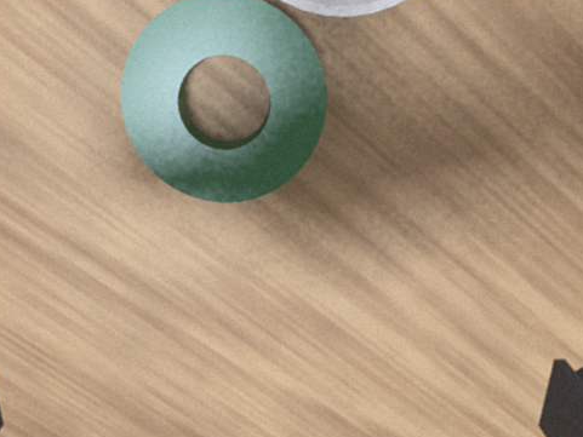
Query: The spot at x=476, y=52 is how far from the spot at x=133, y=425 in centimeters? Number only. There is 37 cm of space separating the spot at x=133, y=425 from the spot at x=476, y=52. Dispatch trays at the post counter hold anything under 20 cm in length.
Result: 37
